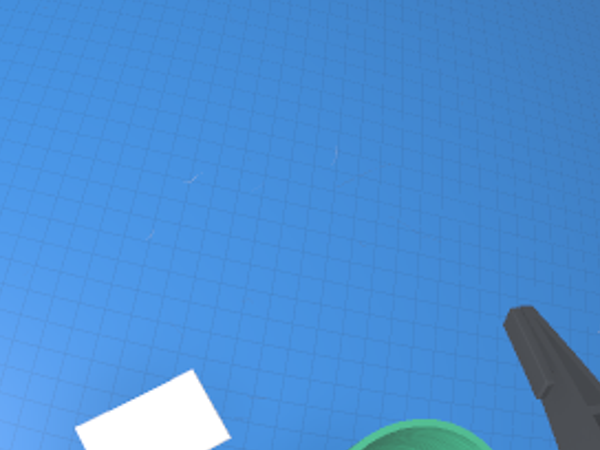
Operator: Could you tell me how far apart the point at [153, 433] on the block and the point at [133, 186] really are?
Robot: 6 inches
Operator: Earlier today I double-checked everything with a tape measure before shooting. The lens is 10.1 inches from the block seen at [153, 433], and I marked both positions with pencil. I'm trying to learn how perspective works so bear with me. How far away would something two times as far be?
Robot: 20.2 inches
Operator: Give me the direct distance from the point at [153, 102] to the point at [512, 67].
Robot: 11 inches
